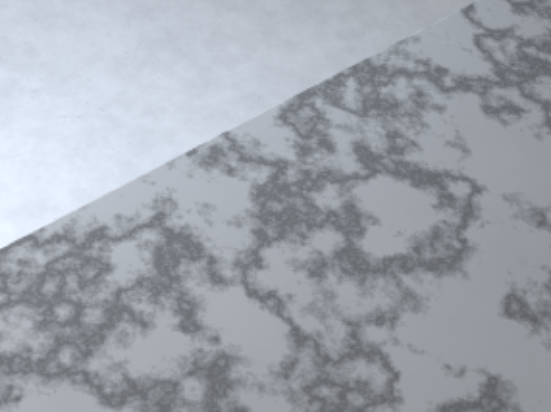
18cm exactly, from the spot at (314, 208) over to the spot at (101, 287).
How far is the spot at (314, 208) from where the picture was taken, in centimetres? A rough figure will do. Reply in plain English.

The distance between the lens and the spot at (314, 208) is 63cm.

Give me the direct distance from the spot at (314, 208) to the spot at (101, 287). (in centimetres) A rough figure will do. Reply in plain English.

In the real scene, the spot at (314, 208) and the spot at (101, 287) are separated by 18cm, point to point.

